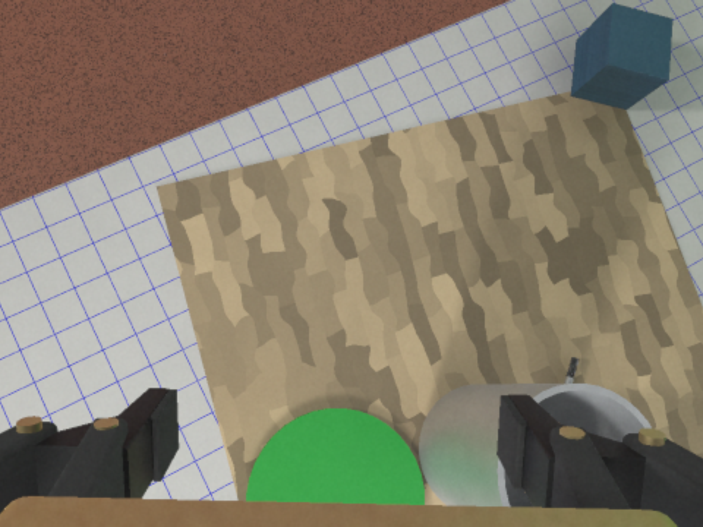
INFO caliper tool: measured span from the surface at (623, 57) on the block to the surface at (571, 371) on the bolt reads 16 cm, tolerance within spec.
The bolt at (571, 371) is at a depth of 31.3 cm.
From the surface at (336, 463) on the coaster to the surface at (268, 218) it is 12.1 cm.
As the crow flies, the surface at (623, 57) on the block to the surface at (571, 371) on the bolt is 16 cm.
